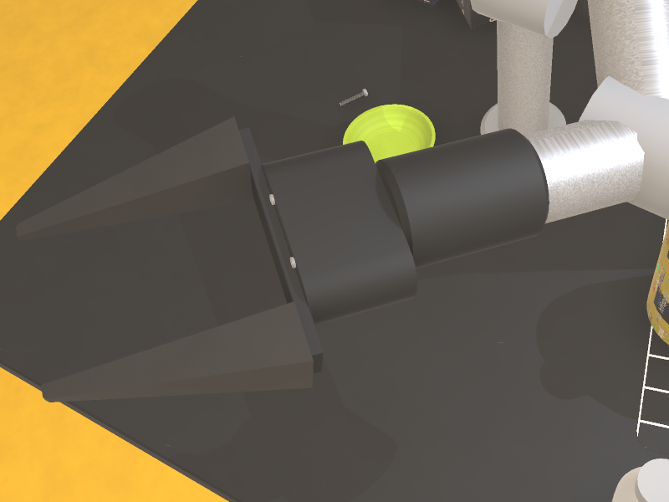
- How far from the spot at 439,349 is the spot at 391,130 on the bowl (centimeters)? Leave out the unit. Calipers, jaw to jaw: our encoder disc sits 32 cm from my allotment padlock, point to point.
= 24.3
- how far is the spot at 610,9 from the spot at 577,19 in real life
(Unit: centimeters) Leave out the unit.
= 47.9
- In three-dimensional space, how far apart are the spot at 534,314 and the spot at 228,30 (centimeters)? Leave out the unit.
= 49.5
